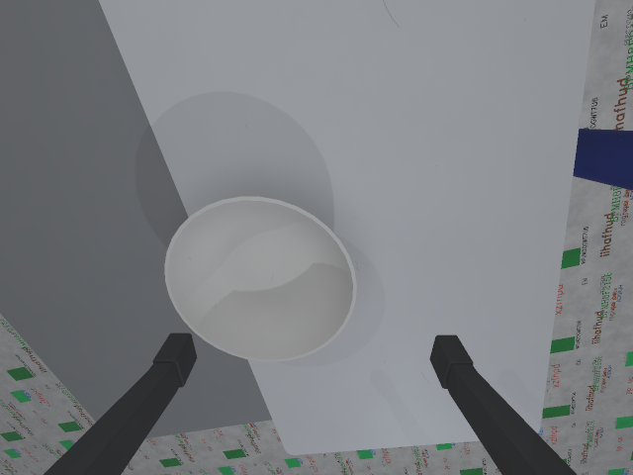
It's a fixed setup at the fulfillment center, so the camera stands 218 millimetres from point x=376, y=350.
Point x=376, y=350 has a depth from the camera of 218 millimetres.
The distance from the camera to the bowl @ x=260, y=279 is 195 millimetres.
